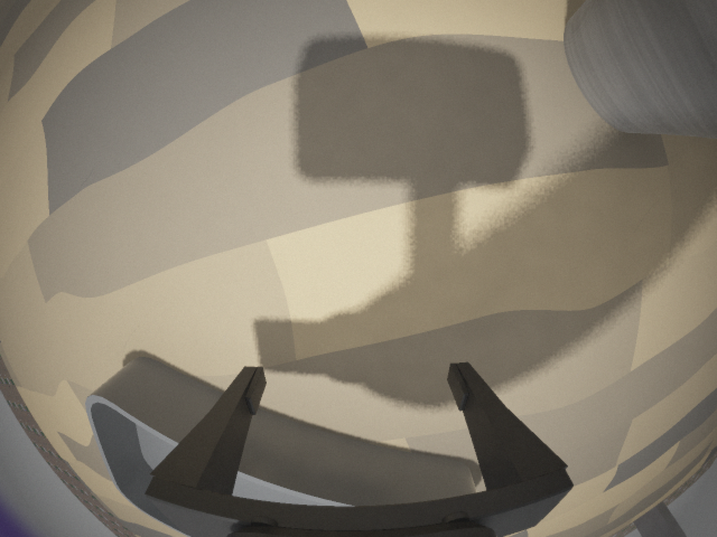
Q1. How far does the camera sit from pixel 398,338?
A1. 10.5 cm from the camera.

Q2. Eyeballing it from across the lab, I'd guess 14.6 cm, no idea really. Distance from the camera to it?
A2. Somewhere near 10.5 cm.

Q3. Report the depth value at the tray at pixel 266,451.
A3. 9.6 cm or so.

